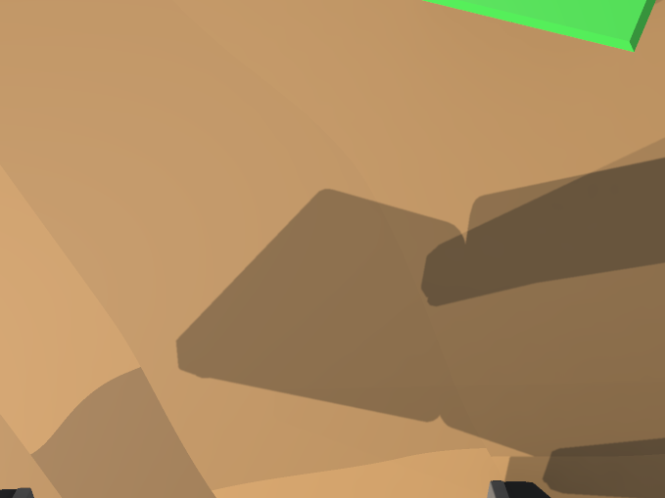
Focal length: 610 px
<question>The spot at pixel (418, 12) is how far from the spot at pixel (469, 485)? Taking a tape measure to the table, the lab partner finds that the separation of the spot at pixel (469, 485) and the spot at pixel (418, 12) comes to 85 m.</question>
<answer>85 m can't be right. It looks like about 85 mm.</answer>
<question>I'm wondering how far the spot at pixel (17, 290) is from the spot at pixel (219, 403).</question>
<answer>Around 52 mm.</answer>
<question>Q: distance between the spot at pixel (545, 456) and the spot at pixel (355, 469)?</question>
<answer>Around 37 mm.</answer>
